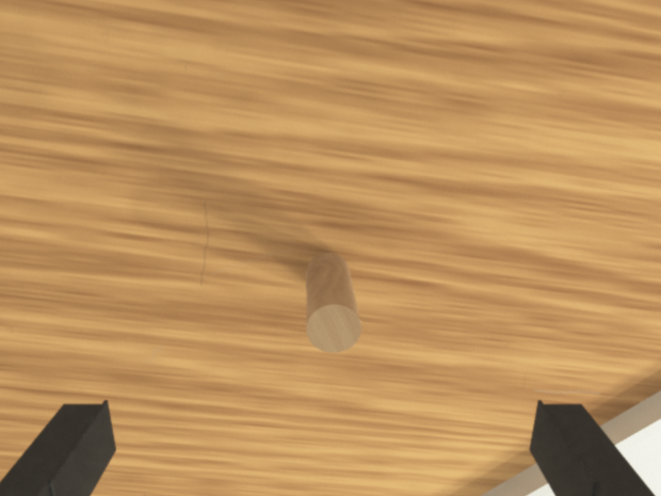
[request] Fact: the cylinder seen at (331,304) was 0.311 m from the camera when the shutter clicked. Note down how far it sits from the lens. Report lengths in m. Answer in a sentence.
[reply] You said it's 0.311 m.
